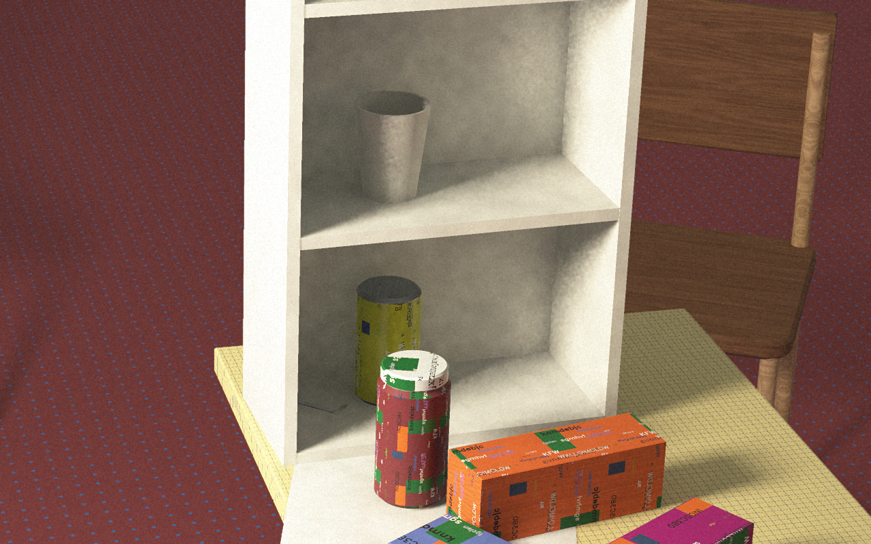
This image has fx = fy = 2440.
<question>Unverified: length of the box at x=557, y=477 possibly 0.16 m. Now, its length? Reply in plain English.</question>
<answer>I'd put the box at x=557, y=477 at 0.21 m.</answer>
